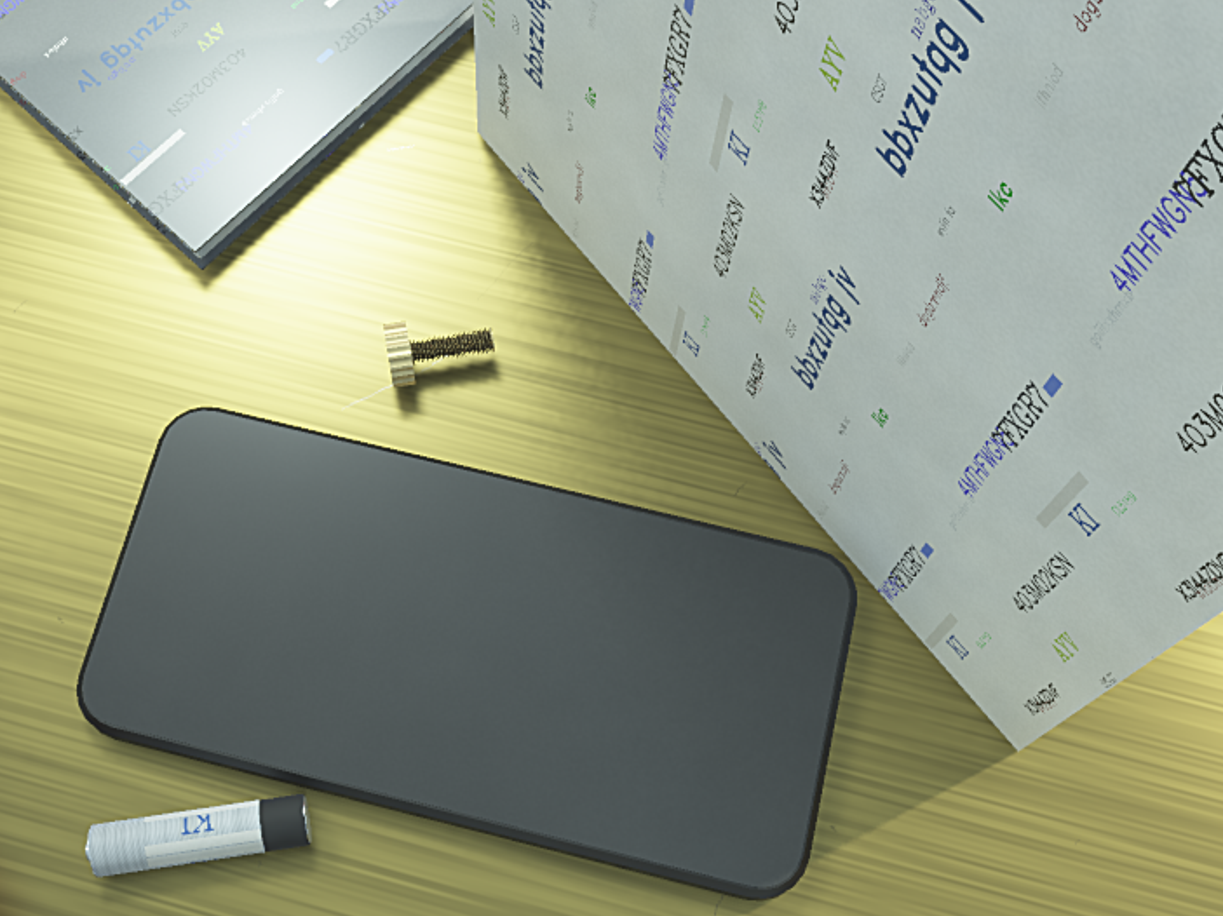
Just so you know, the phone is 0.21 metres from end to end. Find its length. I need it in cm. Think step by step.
Actual size ≈ 21.0 cm (as stated)
There's nothing to calculate: the length is 21.0 cm.
